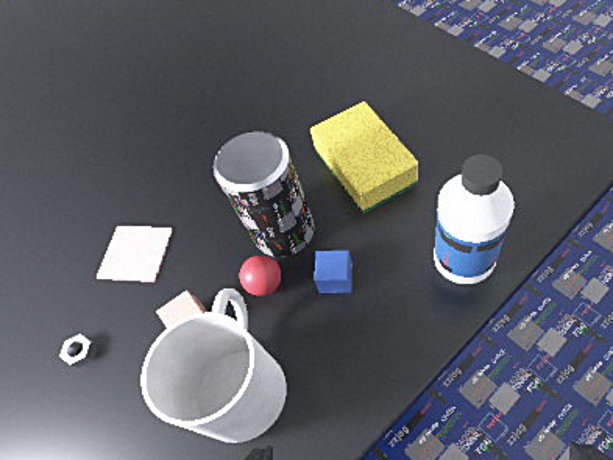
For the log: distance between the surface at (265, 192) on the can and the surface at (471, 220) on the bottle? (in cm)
17.2
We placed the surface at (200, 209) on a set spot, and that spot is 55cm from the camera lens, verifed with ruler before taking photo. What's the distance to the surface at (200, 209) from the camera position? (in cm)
55
